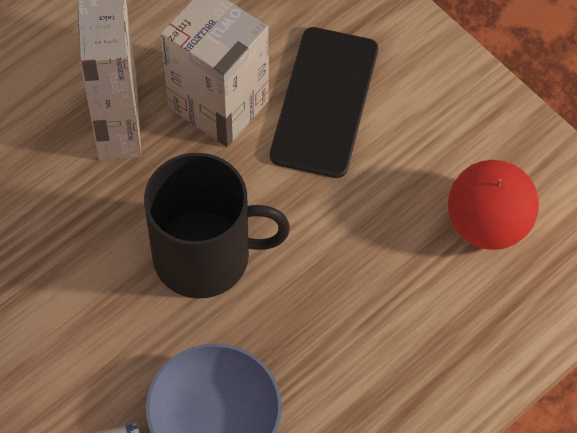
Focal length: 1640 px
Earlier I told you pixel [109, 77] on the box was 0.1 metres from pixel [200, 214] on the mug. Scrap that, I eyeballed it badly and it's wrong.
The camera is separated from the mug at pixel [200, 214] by 1.51 metres.
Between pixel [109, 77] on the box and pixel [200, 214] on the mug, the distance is 0.17 metres.
